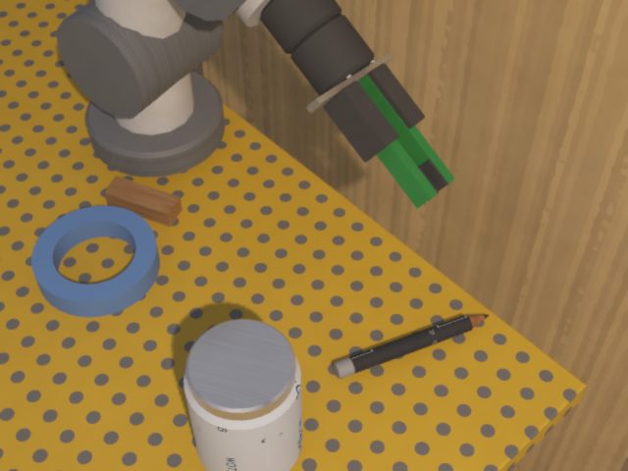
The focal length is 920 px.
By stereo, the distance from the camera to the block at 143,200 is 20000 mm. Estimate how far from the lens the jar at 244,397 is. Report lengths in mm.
642 mm
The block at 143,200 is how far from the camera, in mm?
Roughly 899 mm. The 20000 mm figure must have the wrong number or unit.
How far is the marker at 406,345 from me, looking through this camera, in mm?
795 mm
